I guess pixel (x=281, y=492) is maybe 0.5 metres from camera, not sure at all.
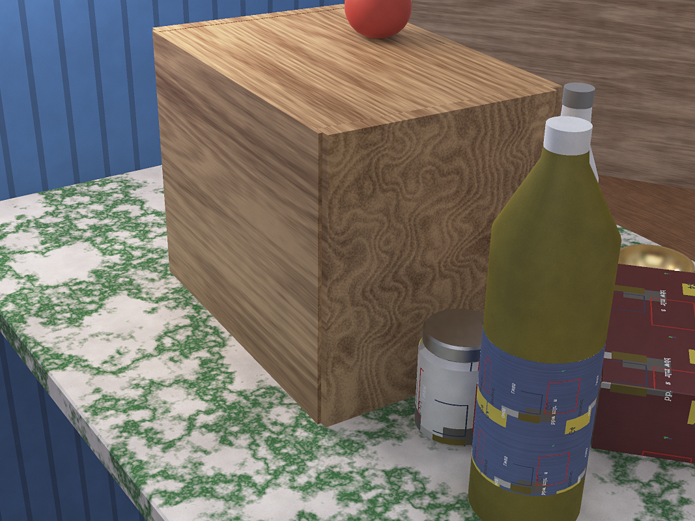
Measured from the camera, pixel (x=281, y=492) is 0.81 metres away.
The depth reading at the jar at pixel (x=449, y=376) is 0.83 metres.
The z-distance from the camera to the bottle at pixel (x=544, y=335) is 0.69 metres.
